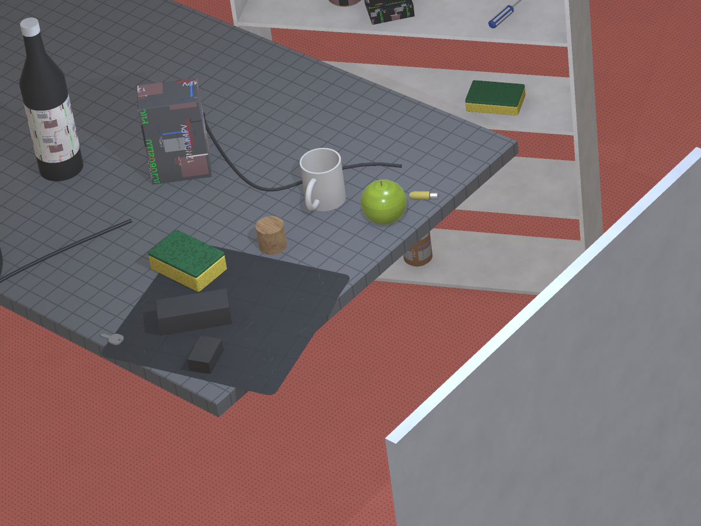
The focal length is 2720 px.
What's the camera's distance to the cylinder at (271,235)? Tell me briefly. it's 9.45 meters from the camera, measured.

Using the given value, 9.45 meters.

